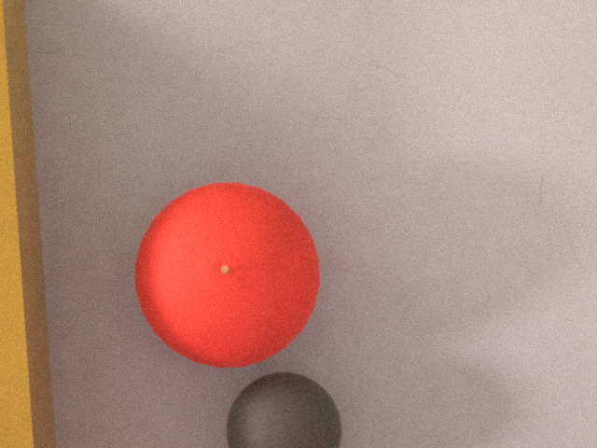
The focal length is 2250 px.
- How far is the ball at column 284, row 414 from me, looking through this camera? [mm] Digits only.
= 809
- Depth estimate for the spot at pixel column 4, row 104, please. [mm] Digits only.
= 784
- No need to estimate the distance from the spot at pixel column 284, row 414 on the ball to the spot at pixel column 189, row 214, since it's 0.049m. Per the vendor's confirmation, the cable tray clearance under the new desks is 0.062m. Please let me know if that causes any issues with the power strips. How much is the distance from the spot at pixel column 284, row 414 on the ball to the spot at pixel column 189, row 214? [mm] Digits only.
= 49
